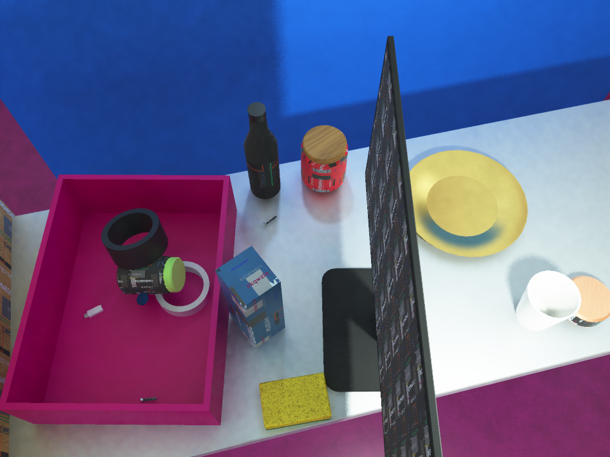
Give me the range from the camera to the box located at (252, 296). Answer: 78.6 cm
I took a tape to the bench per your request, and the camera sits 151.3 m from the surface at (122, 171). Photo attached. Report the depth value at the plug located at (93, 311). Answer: 97.8 cm
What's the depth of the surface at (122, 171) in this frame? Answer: About 151.3 cm, going by the photo. Is 151.3 m a typo?
